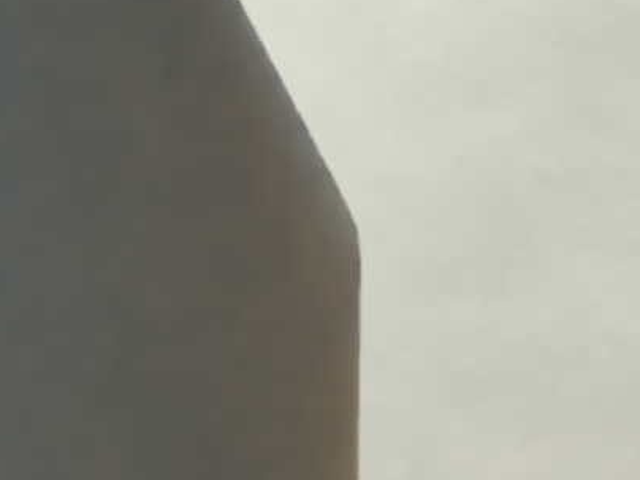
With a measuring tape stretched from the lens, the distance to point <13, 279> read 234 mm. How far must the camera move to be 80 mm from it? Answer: 154 mm
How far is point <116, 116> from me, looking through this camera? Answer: approx. 234 mm
